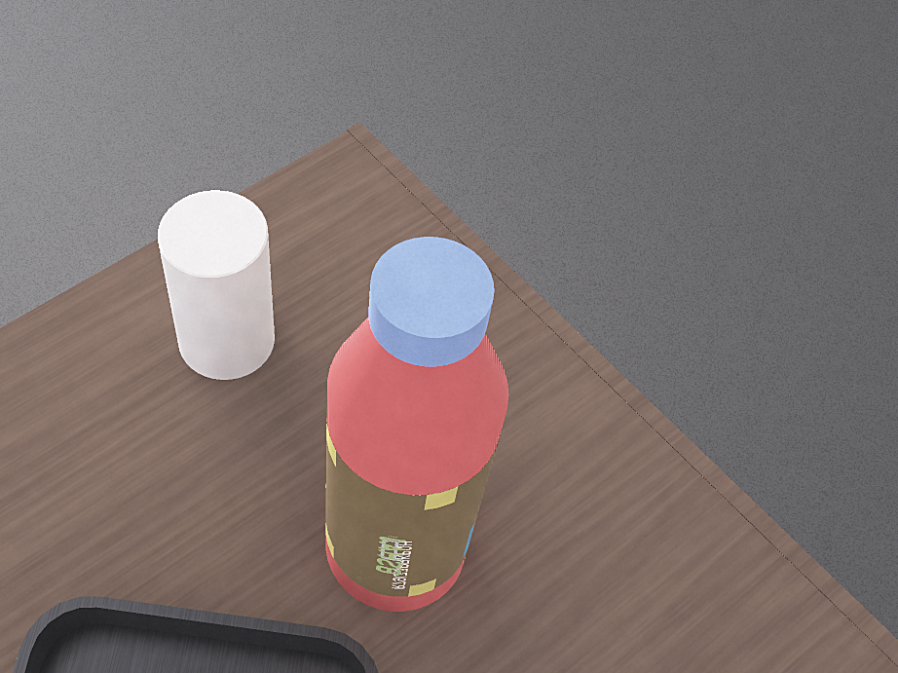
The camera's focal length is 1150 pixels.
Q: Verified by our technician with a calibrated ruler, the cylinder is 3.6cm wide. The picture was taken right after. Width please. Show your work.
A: Physical size = 3.6 cm (your figure)
Answer: 3.6 cm
